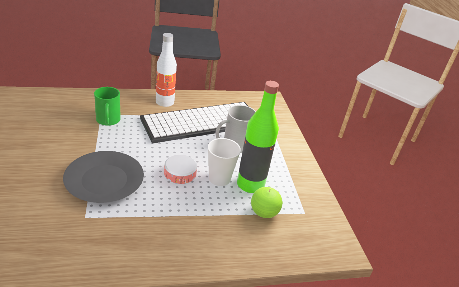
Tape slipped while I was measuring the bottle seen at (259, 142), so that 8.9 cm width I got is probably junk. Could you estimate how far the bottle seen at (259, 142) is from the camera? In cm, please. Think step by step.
Real span ≈ 7.2 cm
Opposite edges: (246, 133), (275, 140)
Span in the image = √((275 − 246)² + (140 − 133)²) = 30 px
Focal length ≈ 430 px
Depth = focal length × real span ÷ span in the image = 430 × 7.2 ÷ 30 = 103.2 cm
